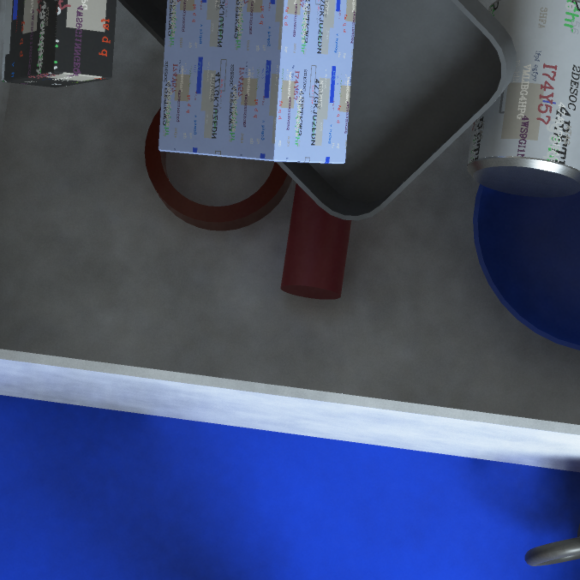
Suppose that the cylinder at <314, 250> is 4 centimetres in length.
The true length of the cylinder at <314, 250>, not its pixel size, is 4 centimetres.
